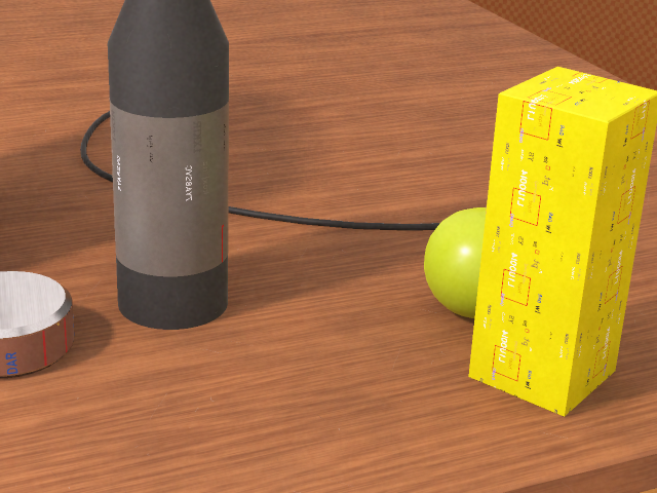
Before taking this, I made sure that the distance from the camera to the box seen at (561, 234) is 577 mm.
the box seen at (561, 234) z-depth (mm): 577
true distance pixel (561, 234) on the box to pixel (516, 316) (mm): 54
